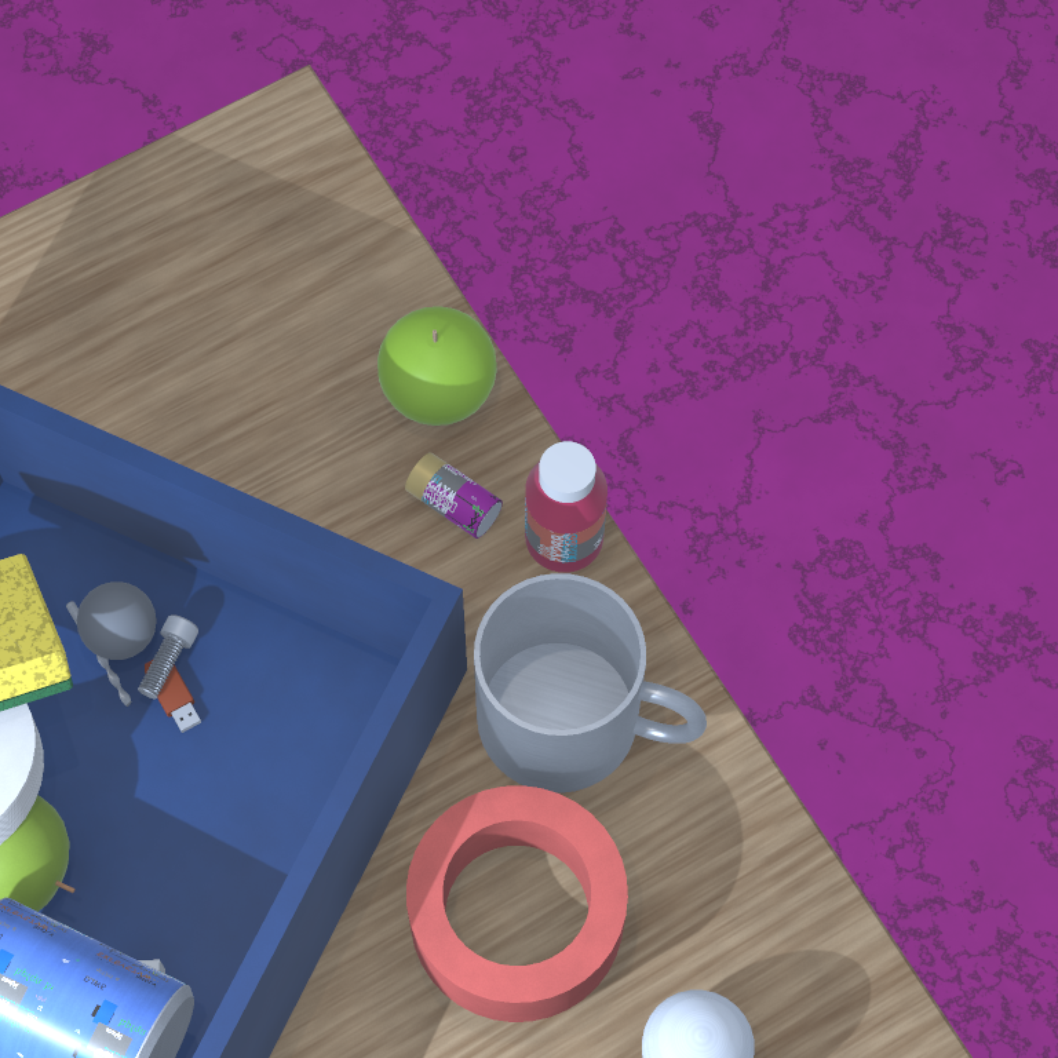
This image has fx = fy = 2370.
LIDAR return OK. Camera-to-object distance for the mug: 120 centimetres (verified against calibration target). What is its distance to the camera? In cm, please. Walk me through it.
Depth: about 120.0 cm (given)
No estimate is needed, so the answer is 120.0 cm.
